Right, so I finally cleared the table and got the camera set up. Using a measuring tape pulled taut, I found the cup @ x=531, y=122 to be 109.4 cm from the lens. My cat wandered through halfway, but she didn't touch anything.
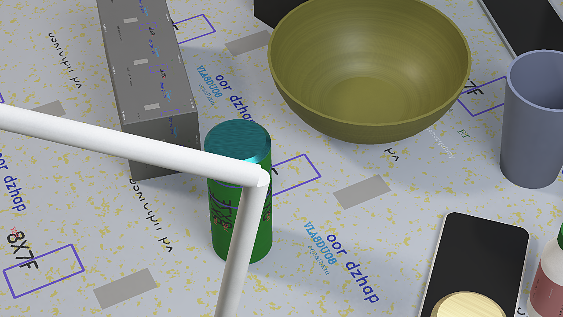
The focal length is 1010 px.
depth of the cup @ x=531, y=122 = 109.4 cm
